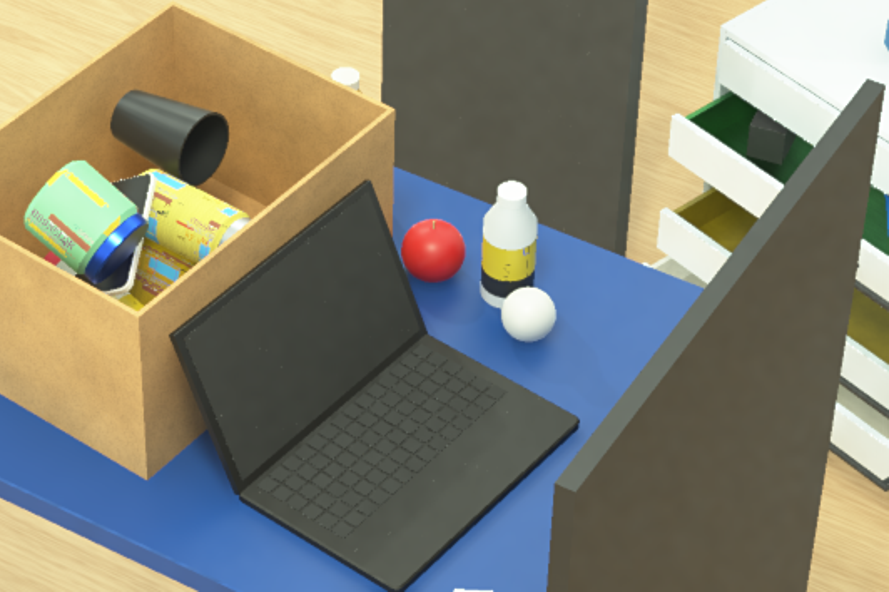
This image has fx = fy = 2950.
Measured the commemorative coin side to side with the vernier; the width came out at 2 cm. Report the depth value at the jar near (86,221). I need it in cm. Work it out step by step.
Real span ≈ 10.6 cm
Endpoints: (45, 186), (126, 257)
Span in the image = √((126 − 45)² + (257 − 186)²) = 108 px
Distance from the camera = focal length × real span / span in the image = 2950 × 10.6 / 108 = 289.5 cm
